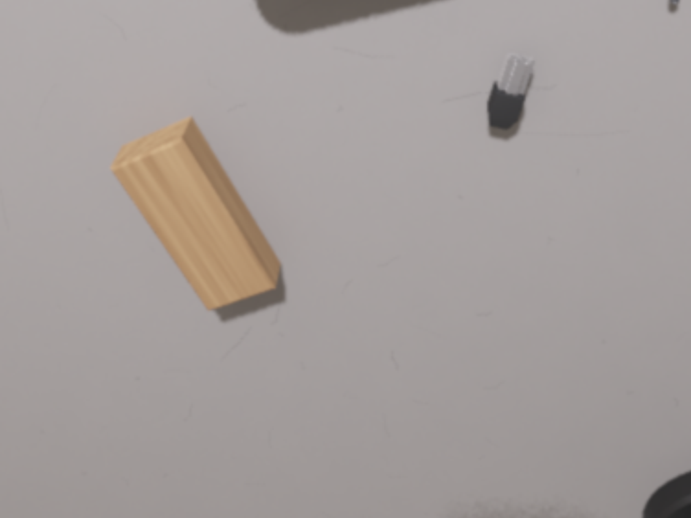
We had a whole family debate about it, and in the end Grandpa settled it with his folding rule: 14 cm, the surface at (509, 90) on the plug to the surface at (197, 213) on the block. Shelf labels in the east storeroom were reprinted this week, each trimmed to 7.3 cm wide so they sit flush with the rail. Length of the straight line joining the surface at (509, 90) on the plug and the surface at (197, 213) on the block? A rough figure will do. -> 14 cm.
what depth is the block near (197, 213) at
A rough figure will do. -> Roughly 39 cm.
